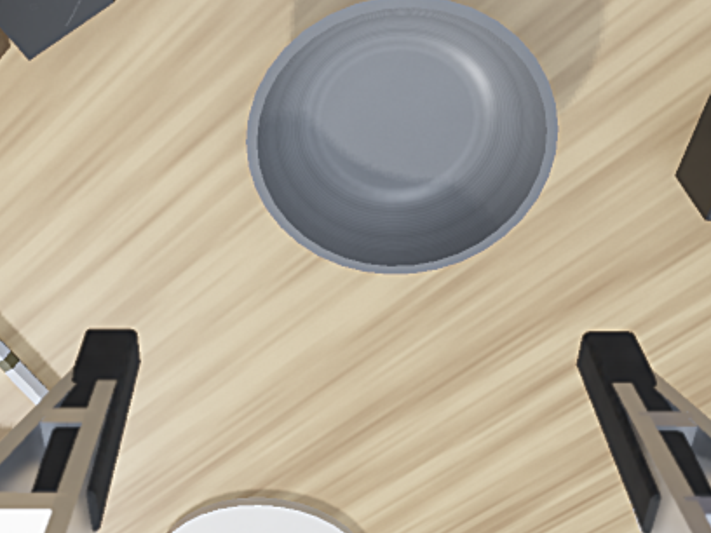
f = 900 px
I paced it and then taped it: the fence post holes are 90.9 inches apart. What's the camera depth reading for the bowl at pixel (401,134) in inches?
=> 10.4
